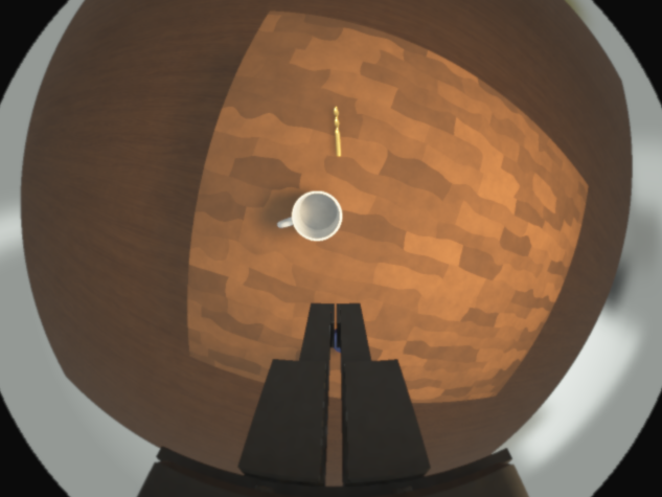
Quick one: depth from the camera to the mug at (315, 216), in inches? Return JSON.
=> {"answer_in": 18.2}
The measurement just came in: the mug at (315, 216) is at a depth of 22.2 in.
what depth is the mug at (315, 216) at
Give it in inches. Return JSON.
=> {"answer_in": 22.2}
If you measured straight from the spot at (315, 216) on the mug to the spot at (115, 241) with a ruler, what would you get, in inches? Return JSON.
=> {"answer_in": 76}
